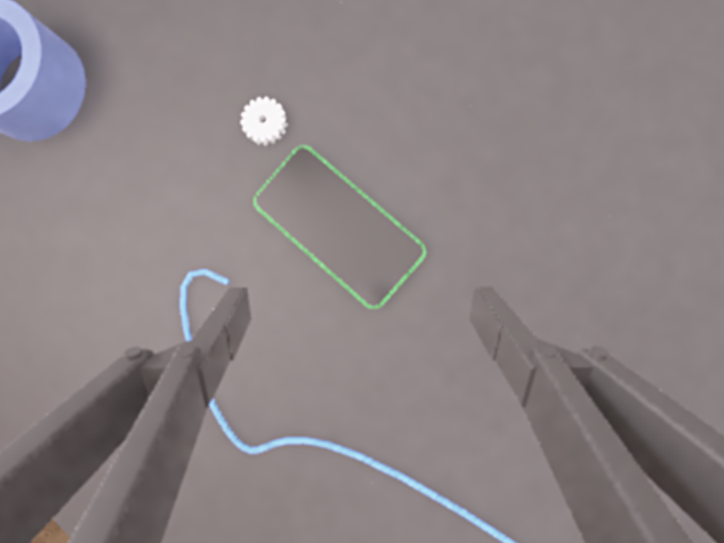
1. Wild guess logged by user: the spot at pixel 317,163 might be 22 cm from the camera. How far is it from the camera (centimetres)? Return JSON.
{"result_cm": 33.3}
